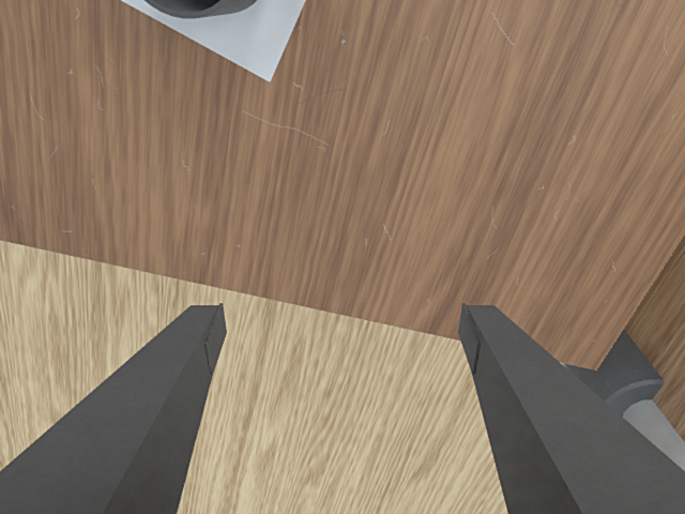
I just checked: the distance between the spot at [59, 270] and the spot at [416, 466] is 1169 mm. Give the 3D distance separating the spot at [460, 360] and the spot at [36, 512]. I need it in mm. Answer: roughly 1309 mm
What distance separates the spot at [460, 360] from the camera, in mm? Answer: roughly 1294 mm
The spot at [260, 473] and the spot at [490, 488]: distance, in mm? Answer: roughly 741 mm
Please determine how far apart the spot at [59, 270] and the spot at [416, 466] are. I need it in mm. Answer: 1169 mm
